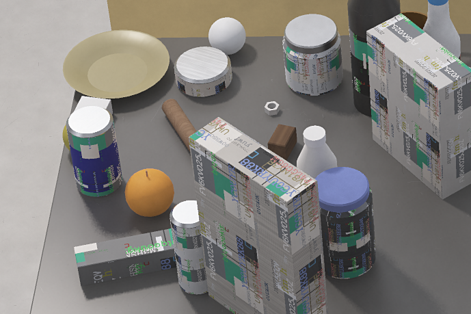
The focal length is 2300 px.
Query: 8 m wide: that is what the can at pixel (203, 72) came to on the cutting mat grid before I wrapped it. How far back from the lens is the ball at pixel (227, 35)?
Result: approximately 347 cm
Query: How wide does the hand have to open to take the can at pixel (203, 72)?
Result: Roughly 8 cm. The 8 m figure must have the wrong number or unit.
